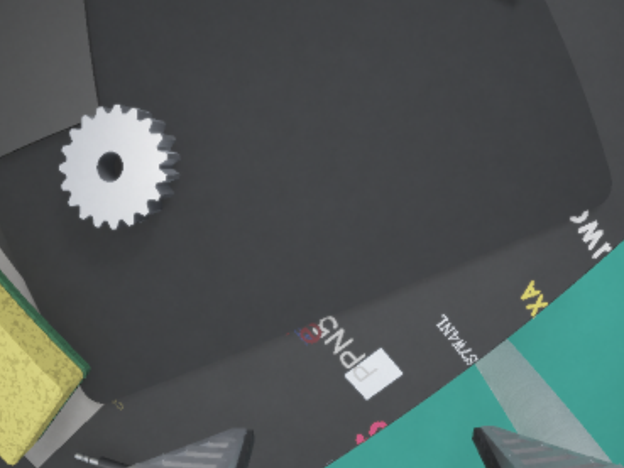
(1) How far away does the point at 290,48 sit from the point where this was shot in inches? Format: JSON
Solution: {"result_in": 6.2}
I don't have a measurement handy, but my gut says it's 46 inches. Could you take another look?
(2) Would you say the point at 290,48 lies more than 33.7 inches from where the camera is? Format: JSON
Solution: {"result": false}
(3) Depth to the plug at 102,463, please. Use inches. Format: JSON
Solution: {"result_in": 7.3}
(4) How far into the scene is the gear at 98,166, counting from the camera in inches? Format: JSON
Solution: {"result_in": 6.1}
